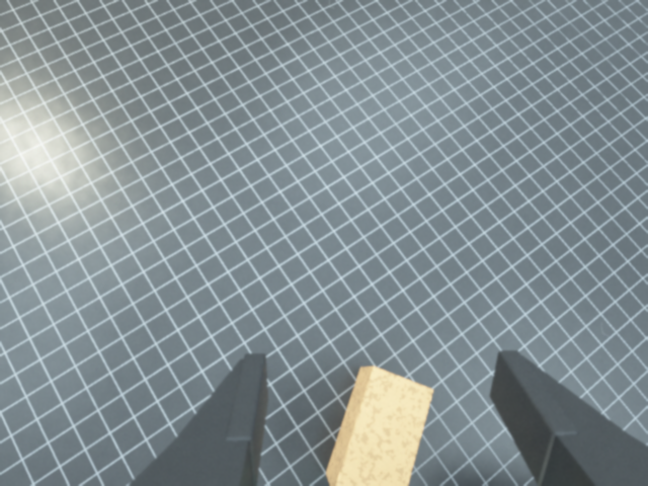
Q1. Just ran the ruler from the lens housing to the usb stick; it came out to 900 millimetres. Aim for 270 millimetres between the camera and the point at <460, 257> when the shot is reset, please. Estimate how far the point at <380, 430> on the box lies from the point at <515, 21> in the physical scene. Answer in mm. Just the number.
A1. 377

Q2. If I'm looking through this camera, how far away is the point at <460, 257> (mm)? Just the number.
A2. 312

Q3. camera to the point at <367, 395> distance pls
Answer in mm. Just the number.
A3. 233

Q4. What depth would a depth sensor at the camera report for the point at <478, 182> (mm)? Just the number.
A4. 333

